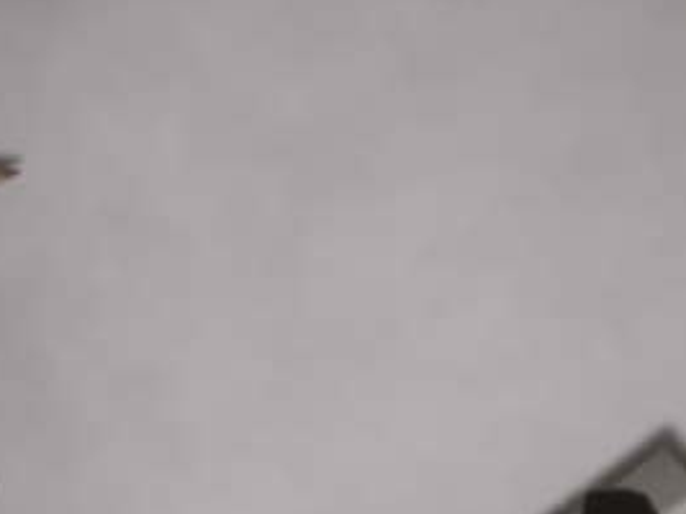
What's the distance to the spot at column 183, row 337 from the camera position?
That's 0.191 m.

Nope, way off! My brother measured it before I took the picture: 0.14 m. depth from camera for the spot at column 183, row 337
The camera is 0.14 m from the spot at column 183, row 337.

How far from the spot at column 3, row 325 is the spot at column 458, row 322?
Straight line: 0.084 m.

